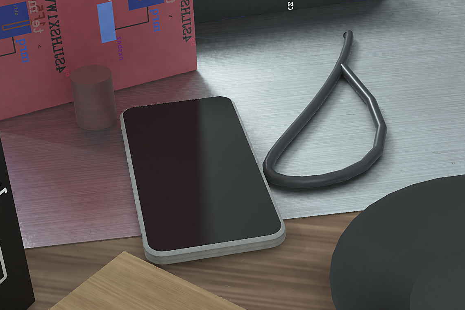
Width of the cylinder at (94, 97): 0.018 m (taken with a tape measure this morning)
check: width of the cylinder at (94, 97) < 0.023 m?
yes
